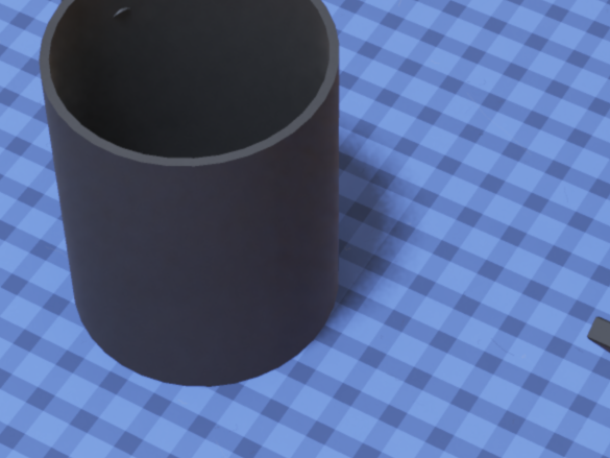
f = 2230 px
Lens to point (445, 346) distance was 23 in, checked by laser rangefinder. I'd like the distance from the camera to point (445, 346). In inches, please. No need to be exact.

23 in

